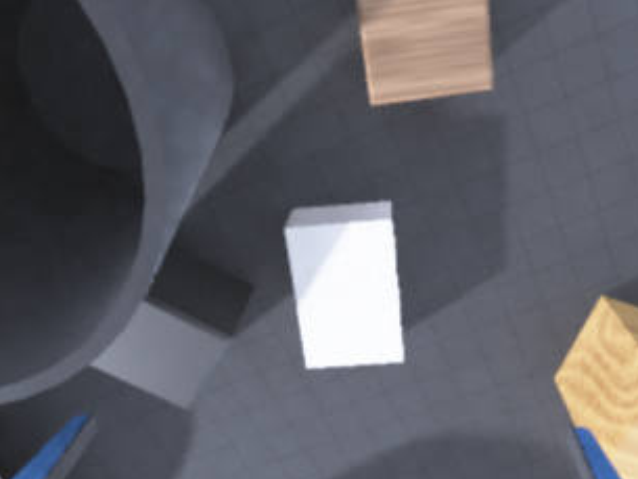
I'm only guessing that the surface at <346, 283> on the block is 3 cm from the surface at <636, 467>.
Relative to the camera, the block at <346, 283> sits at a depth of 17.8 cm.
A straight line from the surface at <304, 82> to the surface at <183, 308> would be 7.3 cm long.
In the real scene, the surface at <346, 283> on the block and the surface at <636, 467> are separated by 9.7 cm, point to point.
